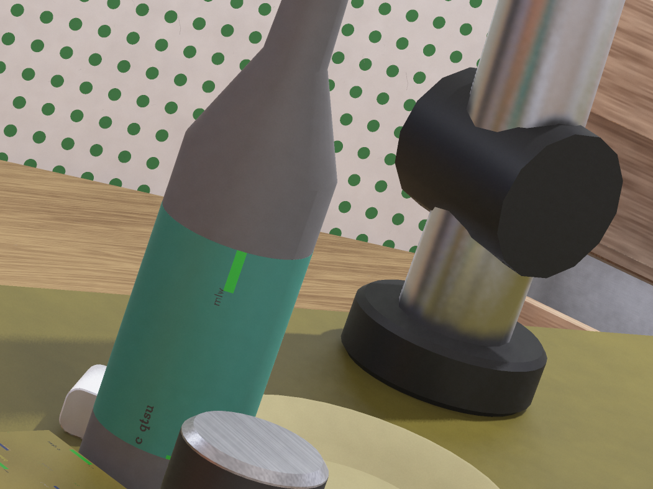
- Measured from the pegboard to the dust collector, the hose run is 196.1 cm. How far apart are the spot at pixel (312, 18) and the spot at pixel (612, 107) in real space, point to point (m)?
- About 1.55 m.
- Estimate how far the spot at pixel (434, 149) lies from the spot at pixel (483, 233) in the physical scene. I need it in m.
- About 0.06 m.
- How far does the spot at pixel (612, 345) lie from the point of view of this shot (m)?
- About 2.19 m.
